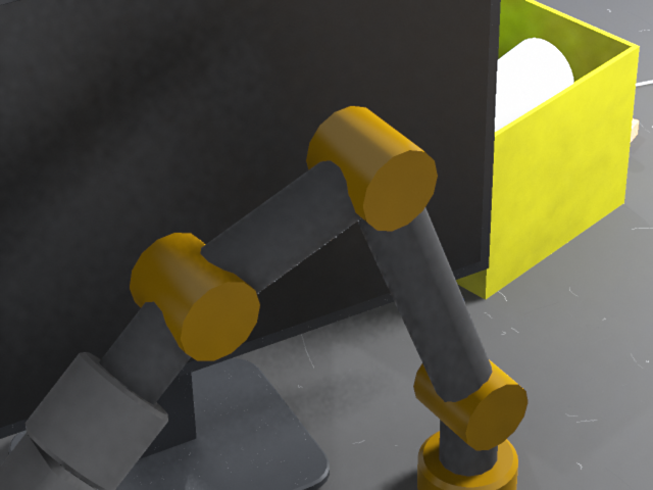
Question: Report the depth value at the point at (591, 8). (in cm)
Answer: About 203.9 centimeters

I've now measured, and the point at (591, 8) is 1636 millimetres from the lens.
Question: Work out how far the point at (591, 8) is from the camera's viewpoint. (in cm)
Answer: 163.6 centimeters

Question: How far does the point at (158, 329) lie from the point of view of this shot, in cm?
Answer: About 93.6 centimeters

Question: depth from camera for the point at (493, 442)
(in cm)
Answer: About 110.8 centimeters

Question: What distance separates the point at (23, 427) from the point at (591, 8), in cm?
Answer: About 74.3 centimeters

